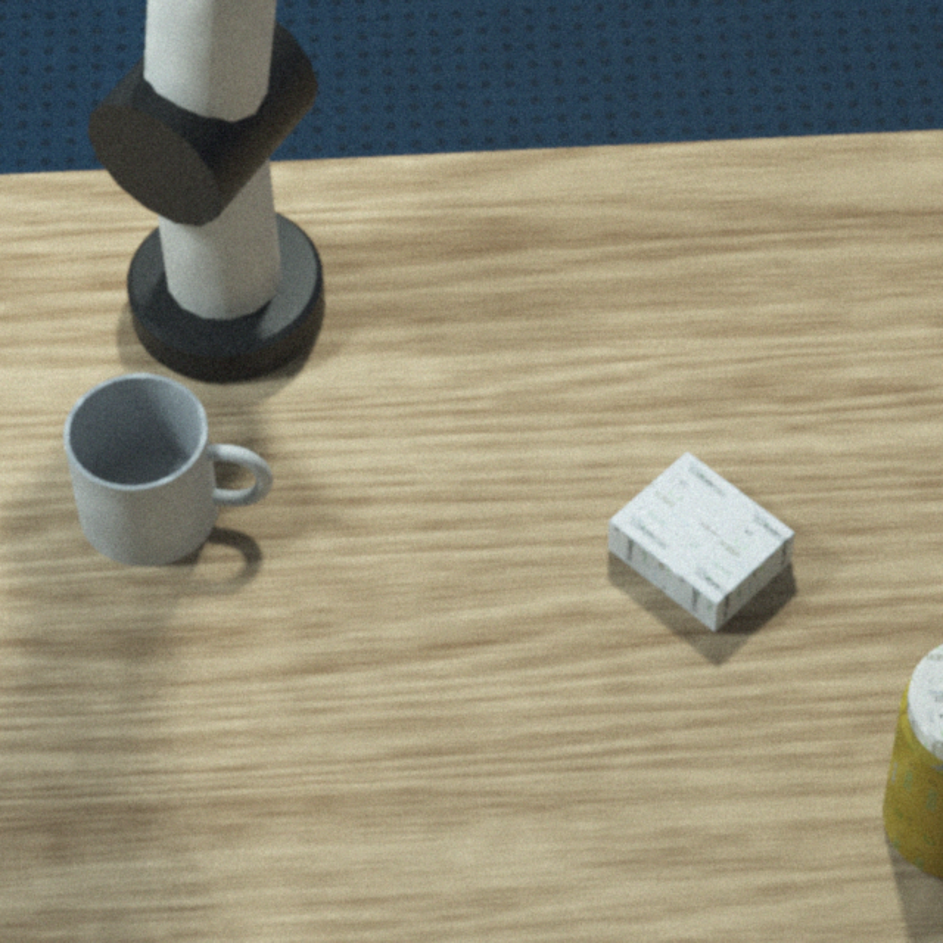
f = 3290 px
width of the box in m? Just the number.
0.09
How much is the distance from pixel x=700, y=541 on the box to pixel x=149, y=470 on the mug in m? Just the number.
0.34
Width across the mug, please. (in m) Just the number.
0.09
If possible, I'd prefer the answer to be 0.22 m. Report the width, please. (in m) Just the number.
0.09
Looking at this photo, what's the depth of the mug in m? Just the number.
1.99
